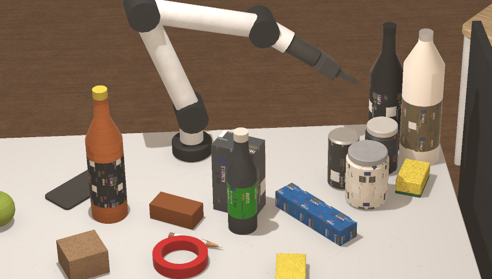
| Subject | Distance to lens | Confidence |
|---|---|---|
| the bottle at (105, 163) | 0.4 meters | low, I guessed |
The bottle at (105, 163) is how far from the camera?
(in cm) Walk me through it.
Physical size ≈ 7.4 cm
Edge pixels: (87, 156), (123, 152)
Apparent size = √((123 - 87)² + (156 - 152)²) = 36 px
Focal length ≈ 1390 px
Distance from the camera = focal length · physical size / apparent size = 1390 · 7.4 / 36 = 285.7 cm
